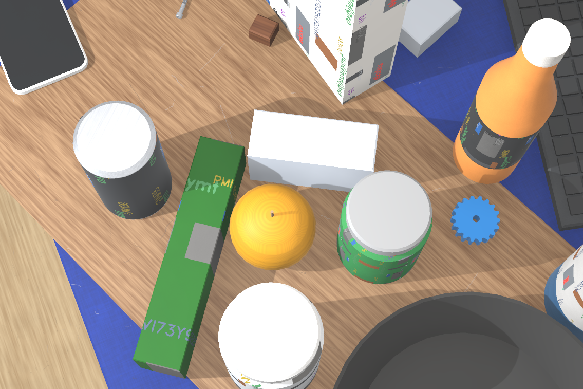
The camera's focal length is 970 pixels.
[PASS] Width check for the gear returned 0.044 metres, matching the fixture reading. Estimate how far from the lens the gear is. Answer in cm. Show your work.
True span ≈ 4.4 cm (given)
Endpoints: (456, 206), (494, 235)
Span in the image = √((494 - 456)² + (235 - 206)²) = 48 px
Depth = focal length × true span / span in the image = 970 × 4.4 / 48 = 88.9 cm
